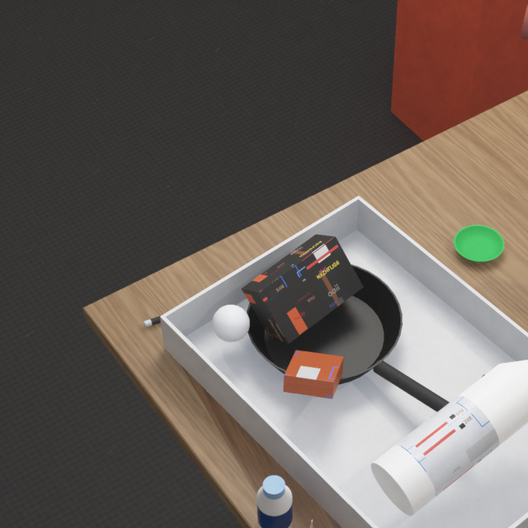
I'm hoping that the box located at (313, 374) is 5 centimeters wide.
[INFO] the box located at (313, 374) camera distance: 192 centimeters
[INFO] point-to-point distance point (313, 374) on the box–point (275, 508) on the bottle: 22 centimeters
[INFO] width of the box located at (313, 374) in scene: 8 centimeters
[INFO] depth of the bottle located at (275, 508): 179 centimeters
